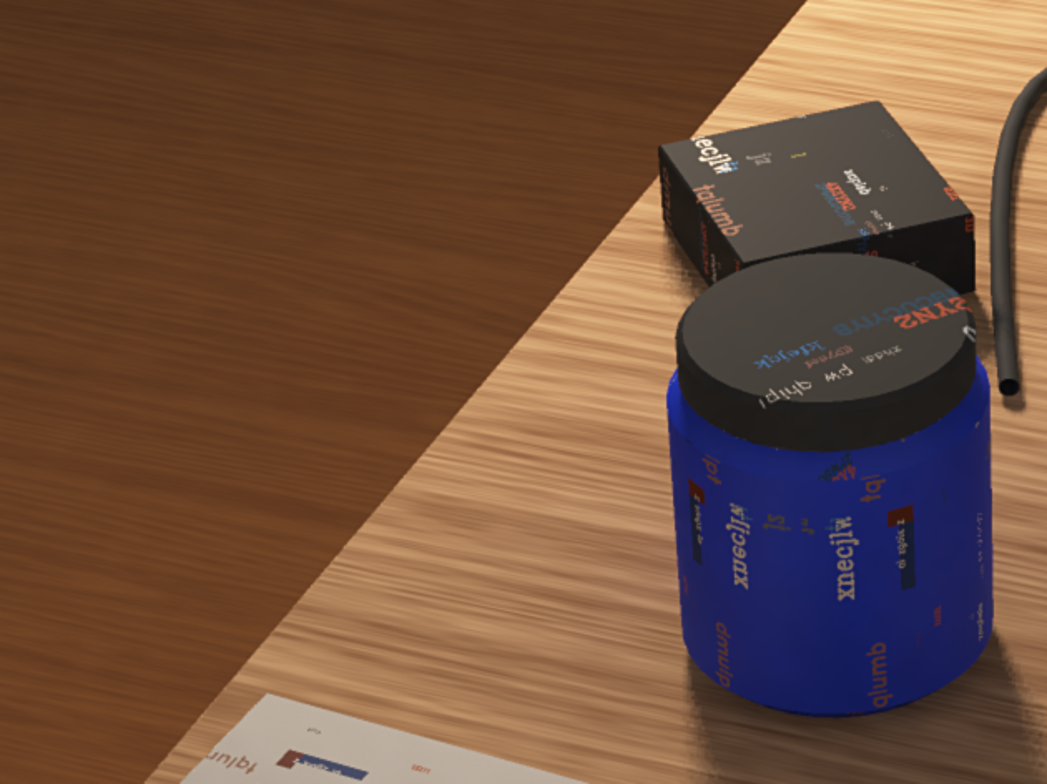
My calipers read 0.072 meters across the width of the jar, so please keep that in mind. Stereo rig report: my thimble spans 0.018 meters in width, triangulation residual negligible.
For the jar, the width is 0.072 meters.
